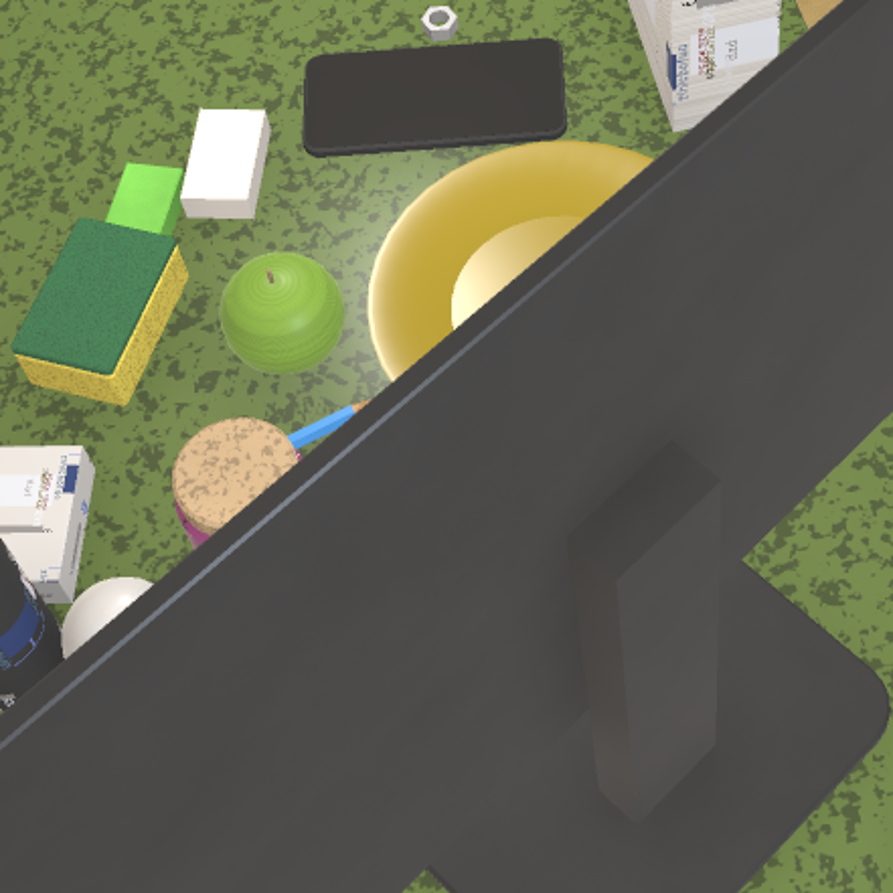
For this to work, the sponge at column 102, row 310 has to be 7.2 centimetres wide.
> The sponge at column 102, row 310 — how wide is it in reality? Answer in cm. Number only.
6.8
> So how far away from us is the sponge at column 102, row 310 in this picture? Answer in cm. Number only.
104.3
